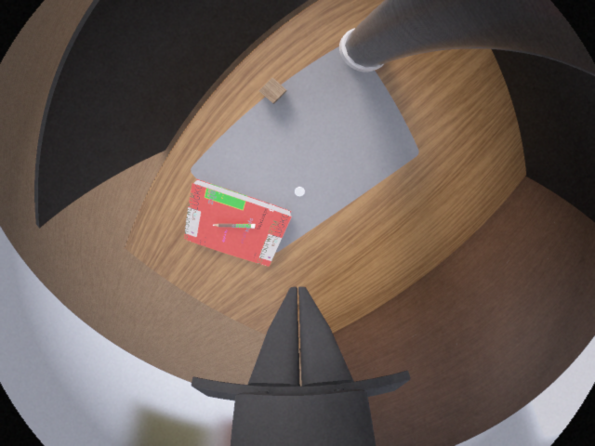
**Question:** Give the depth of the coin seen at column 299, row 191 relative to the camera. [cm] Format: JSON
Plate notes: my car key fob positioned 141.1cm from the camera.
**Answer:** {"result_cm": 42.7}

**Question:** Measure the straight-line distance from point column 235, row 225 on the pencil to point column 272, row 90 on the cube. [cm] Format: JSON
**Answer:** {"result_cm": 27.1}

